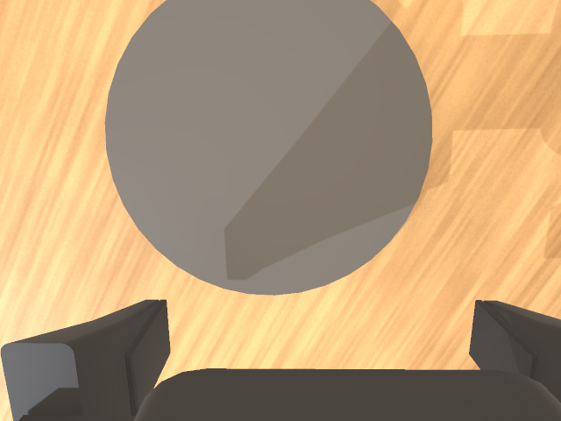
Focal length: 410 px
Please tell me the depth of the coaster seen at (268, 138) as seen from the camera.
12.7 centimeters.
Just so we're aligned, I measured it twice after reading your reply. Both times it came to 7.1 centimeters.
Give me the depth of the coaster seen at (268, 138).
7.1 centimeters.
